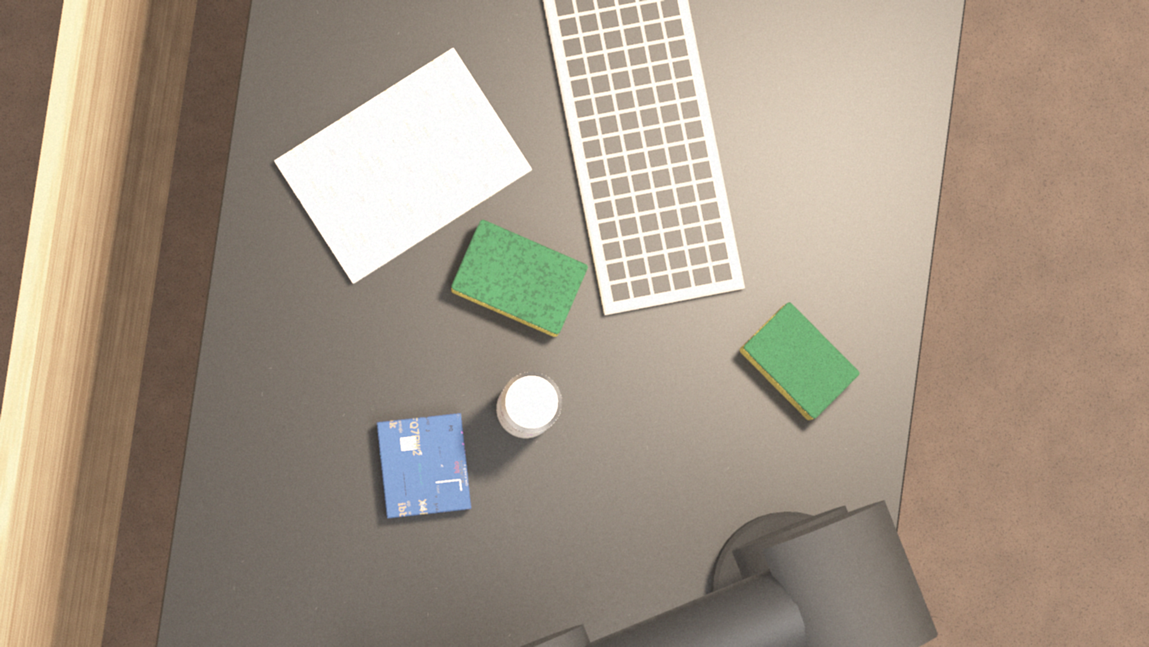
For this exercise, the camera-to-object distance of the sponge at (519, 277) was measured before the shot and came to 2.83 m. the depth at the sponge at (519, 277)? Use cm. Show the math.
Distance from the camera ≈ 283.0 cm (given)
There's nothing to calculate: the depth is 283.0 cm.
